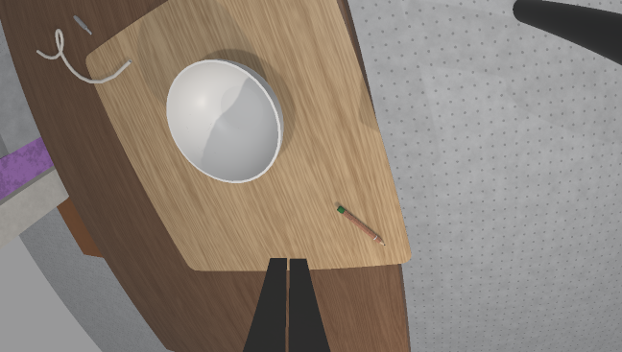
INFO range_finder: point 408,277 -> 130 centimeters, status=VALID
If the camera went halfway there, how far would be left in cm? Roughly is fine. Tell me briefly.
It works out to 65 centimeters.
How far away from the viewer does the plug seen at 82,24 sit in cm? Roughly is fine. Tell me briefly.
The distance between the lens and the plug seen at 82,24 is 35 centimeters.
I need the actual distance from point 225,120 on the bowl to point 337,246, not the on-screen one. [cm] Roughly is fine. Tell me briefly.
A string stretched from point 225,120 on the bowl to point 337,246 would measure 18 centimeters.
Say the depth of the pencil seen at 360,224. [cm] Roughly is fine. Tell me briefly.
The pencil seen at 360,224 is at a depth of 36 centimeters.
